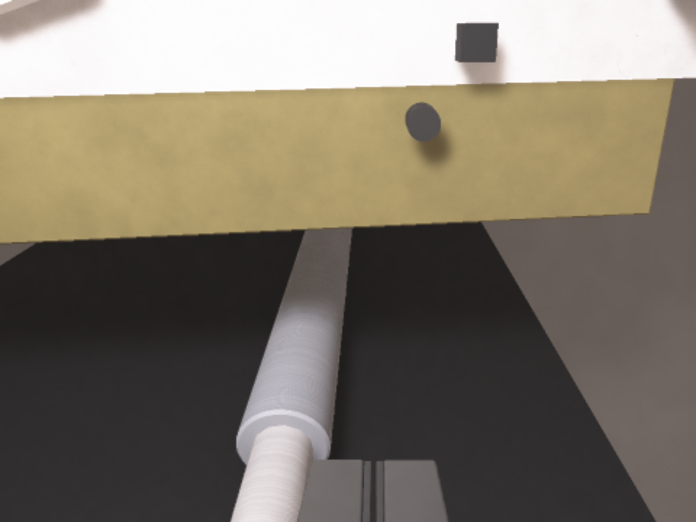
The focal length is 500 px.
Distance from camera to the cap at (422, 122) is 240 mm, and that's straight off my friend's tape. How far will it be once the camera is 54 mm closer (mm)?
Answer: 186
